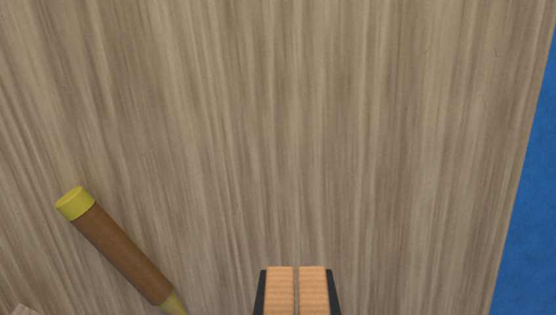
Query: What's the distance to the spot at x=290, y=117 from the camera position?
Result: 0.22 m.
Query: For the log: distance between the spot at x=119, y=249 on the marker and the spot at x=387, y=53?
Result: 0.19 m.
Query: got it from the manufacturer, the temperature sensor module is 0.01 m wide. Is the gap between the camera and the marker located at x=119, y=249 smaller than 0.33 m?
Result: Yes.
